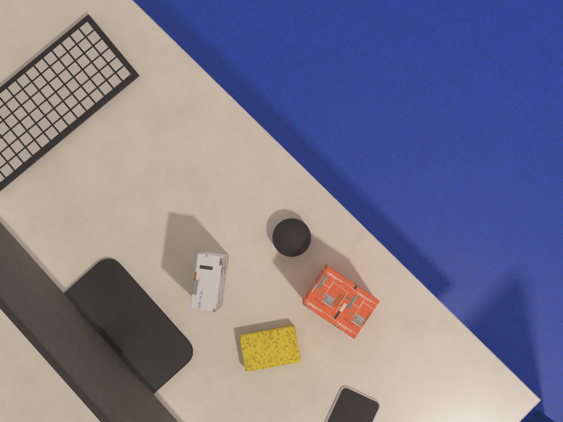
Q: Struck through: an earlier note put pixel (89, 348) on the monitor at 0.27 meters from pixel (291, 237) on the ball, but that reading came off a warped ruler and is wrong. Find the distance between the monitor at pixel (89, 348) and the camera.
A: About 1.78 meters
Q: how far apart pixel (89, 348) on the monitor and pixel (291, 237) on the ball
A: About 0.39 meters
